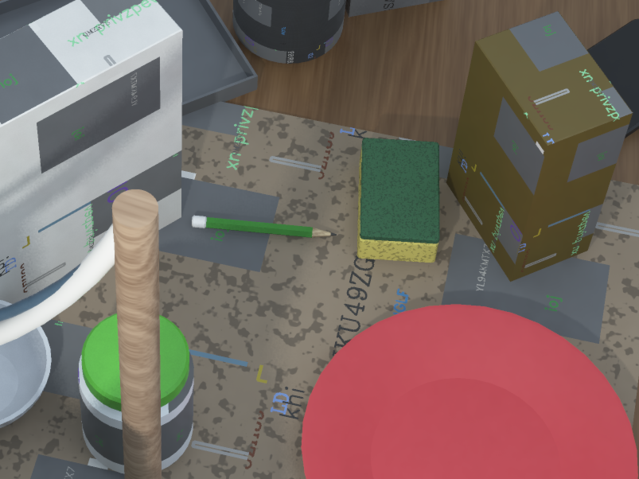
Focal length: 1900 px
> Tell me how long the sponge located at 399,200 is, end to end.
About 0.09 m
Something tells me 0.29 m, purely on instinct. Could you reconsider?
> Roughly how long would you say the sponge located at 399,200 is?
About 0.09 m
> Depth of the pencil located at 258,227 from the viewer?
About 1.36 m
